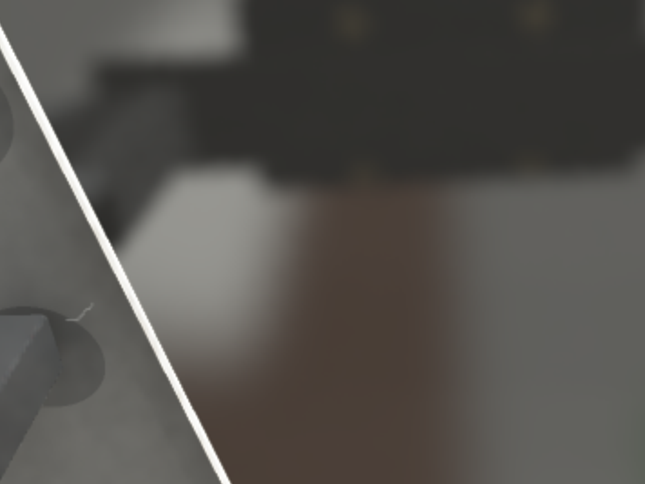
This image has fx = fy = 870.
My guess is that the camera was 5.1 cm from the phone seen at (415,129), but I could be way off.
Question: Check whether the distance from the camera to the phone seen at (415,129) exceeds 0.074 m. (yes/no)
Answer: Yes

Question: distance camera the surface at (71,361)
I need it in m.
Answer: 0.121 m

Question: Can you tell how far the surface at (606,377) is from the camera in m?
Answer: 0.104 m

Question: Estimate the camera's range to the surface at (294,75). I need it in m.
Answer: 0.086 m

